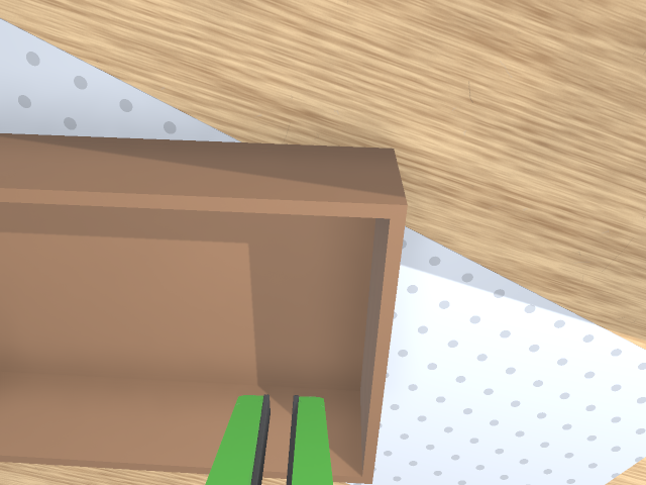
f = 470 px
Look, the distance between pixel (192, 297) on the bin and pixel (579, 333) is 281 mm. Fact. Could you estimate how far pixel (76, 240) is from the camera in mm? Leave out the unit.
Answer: 318
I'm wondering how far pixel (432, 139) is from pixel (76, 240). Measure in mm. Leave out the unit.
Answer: 242
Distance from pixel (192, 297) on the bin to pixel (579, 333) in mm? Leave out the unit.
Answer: 281
